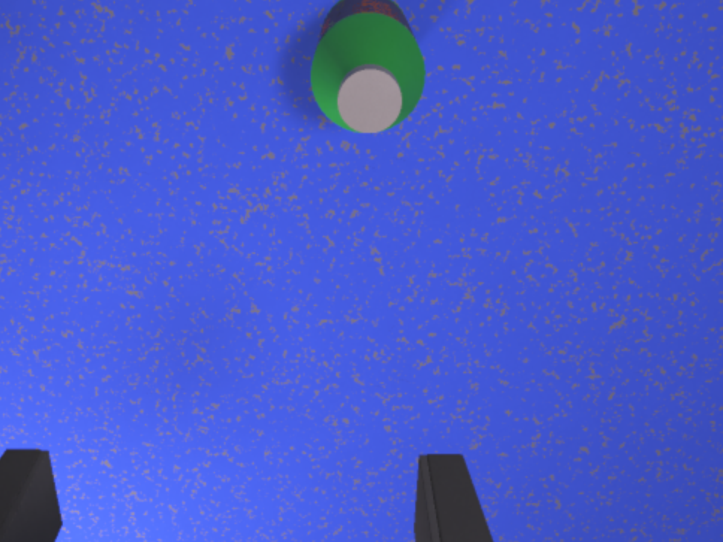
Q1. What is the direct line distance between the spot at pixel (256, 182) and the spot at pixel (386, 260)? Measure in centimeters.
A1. I'd say 11.8 centimetres.

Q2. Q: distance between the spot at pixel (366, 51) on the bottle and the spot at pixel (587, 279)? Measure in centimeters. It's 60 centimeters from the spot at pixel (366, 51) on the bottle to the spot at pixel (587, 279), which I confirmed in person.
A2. According to the information above, 60 centimetres.

